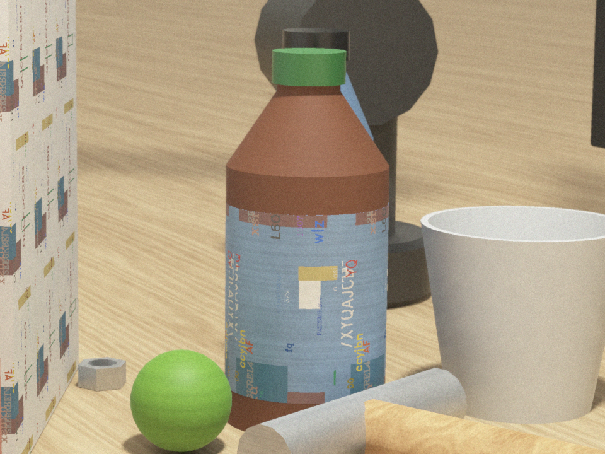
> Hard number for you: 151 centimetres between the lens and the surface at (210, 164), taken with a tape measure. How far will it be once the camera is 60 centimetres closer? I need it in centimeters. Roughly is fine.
91 centimetres
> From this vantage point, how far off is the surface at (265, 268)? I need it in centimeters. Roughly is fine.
Approximately 73 centimetres
